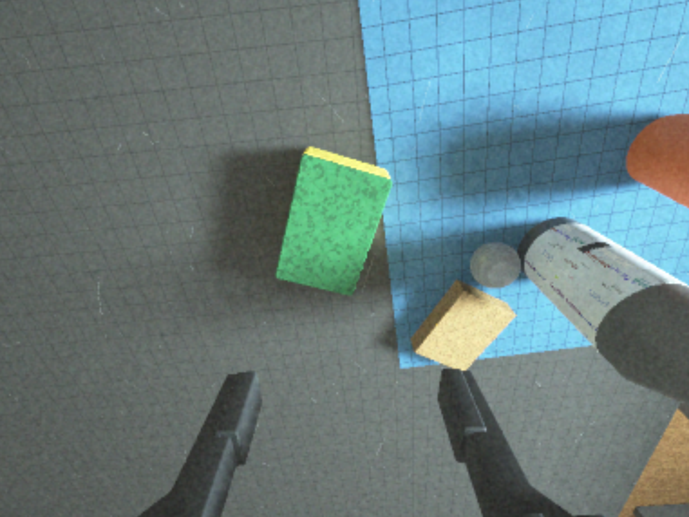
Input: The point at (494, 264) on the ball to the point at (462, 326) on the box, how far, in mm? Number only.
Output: 76
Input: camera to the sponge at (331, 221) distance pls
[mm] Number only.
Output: 249
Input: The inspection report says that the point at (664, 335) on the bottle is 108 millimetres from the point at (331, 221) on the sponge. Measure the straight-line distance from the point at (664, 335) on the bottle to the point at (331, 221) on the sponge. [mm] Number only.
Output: 108
